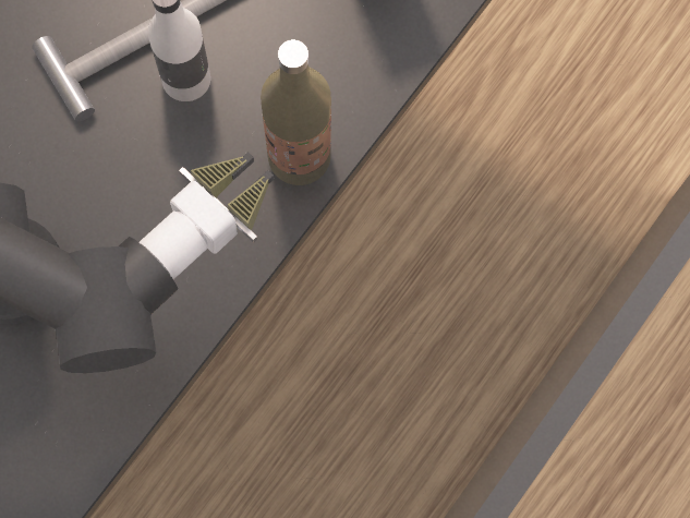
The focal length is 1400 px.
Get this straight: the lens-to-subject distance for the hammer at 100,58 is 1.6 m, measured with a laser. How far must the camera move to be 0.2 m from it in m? 1.4 m
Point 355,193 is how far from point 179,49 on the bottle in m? Approximately 0.9 m
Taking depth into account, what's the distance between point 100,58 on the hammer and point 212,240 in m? Approximately 0.4 m
